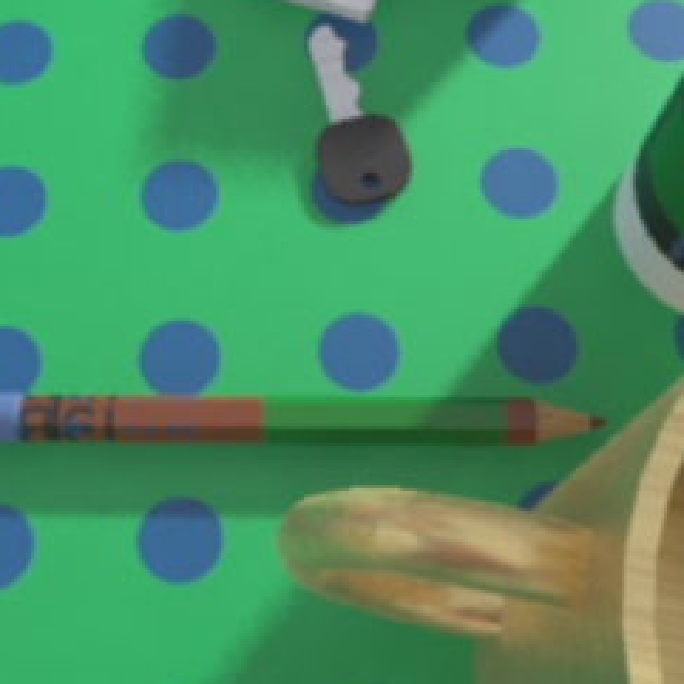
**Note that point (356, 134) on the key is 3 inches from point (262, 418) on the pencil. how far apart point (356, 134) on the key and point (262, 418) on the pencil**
Straight line: 3 inches.

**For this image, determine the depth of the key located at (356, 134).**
The depth is 11 inches.

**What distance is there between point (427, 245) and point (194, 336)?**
It comes to 2.3 inches.

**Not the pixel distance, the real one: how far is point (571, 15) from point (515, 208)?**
It comes to 2.2 inches.

